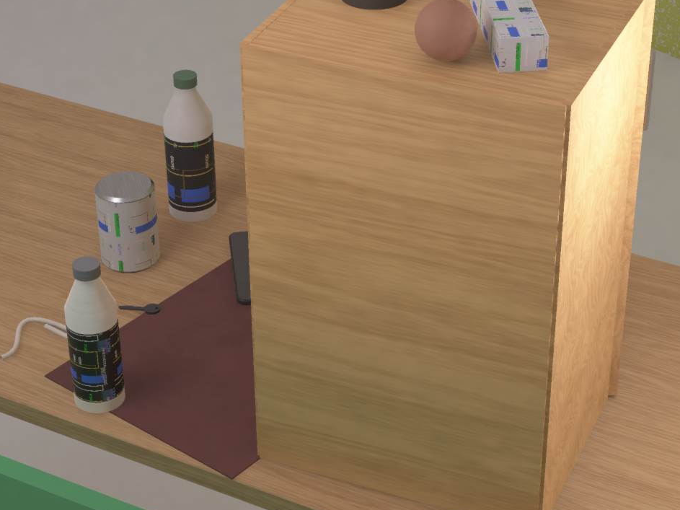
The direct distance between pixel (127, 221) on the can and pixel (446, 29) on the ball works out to 0.72 meters.
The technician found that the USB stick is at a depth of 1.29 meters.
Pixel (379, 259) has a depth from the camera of 1.68 meters.
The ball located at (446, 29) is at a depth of 1.55 meters.
